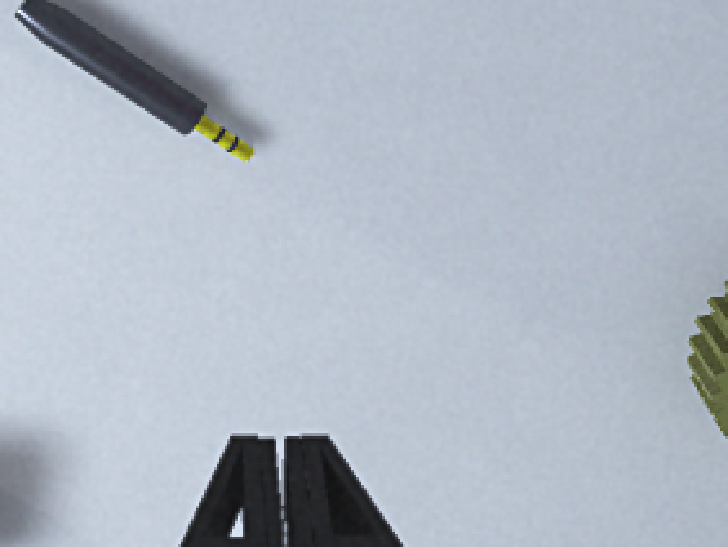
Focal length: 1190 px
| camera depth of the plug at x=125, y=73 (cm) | 22 |
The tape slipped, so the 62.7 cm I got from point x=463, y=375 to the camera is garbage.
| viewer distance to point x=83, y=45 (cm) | 21.6 |
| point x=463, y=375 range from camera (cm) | 27.9 |
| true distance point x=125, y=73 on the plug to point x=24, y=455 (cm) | 10.4 |
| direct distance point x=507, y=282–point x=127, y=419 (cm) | 9.1 |
